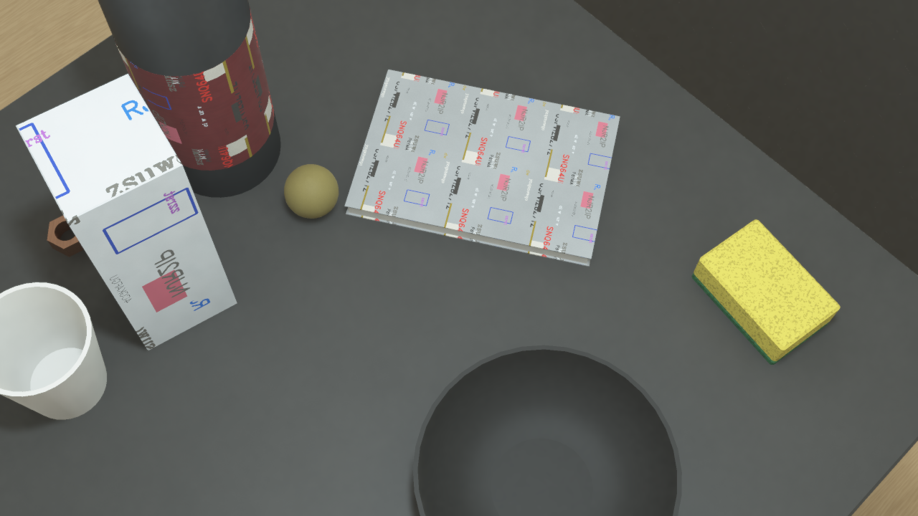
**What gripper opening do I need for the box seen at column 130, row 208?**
7 centimeters.

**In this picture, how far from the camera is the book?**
84.4 centimeters.

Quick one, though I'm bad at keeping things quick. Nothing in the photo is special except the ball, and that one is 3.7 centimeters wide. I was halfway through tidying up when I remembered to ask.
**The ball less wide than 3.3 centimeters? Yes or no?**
No.

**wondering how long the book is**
17.6 centimeters.

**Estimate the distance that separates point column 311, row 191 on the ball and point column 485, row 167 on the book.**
12.7 centimeters.

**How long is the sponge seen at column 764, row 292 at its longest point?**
8.5 centimeters.

